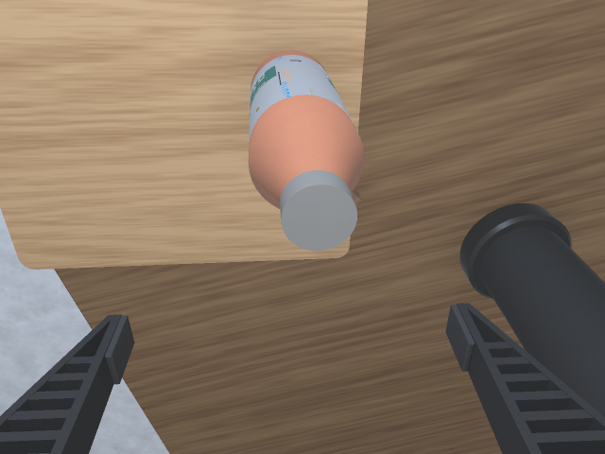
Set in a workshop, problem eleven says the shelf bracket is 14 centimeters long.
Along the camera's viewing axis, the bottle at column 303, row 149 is 20.4 centimeters out.
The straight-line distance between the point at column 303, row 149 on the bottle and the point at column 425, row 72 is 18.1 centimeters.
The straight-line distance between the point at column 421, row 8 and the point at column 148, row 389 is 42 centimeters.
